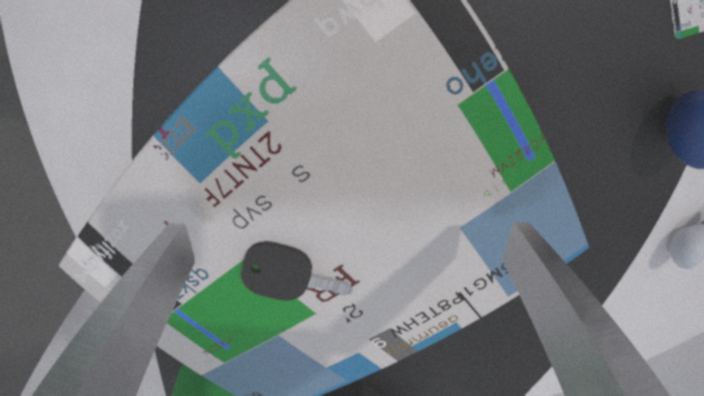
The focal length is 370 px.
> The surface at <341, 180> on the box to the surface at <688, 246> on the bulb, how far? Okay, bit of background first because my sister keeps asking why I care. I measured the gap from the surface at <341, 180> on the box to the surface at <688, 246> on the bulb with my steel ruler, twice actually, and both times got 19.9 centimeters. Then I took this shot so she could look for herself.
19.9 centimeters
